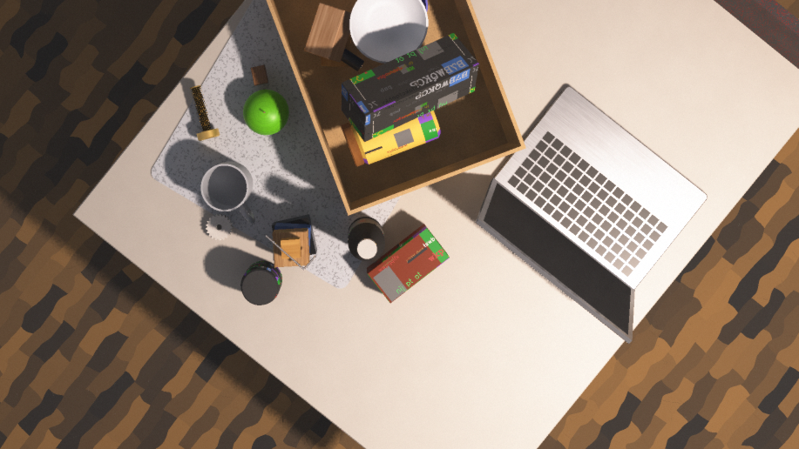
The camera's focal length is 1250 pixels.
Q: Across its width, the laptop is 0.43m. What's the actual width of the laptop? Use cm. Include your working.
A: Real size = 43.0 cm (your figure)
So the width is 43.0 cm.
